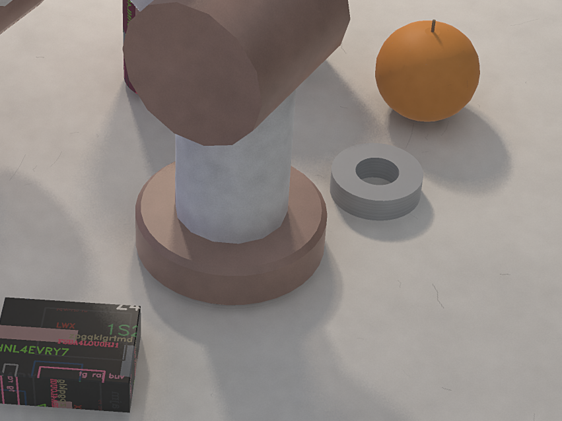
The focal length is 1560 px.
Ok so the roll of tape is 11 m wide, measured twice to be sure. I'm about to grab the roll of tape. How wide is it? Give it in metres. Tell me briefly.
That 11 m doesn't fit this picture. I'd estimate 0.066 m.
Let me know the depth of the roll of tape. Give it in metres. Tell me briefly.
Somewhere near 1.123 m.
